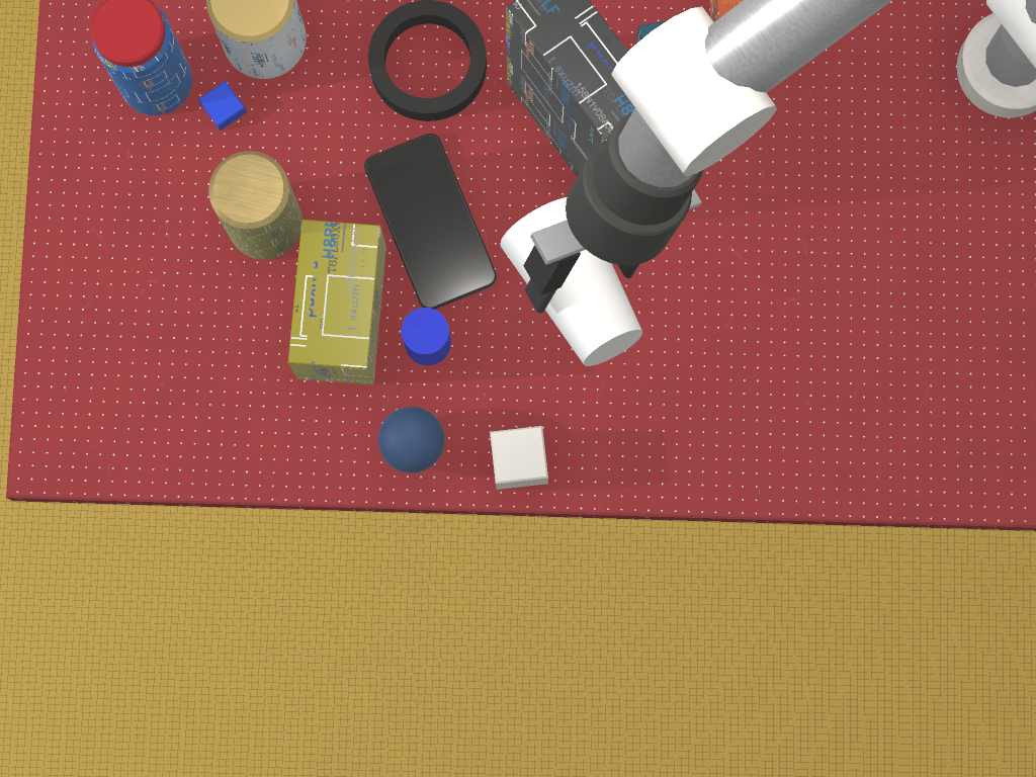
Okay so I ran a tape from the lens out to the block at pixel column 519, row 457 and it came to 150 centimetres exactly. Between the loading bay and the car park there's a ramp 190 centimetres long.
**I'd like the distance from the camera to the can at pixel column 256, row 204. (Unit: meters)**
1.46m

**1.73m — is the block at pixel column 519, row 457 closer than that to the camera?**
yep

